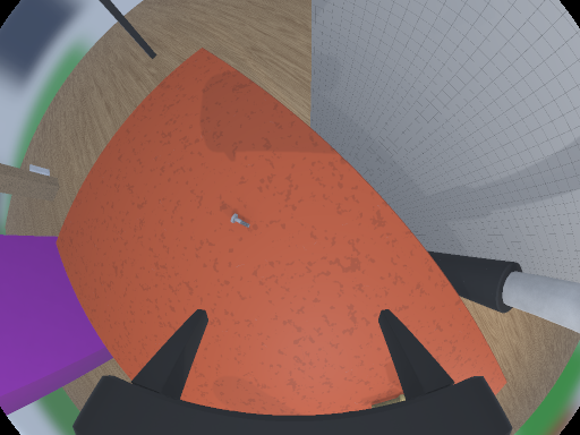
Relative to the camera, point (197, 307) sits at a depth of 26.7 cm.
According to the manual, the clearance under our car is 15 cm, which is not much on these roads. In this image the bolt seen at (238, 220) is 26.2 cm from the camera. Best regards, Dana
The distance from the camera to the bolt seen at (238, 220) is 26.2 cm.
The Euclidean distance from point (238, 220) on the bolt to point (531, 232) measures 68.2 cm.
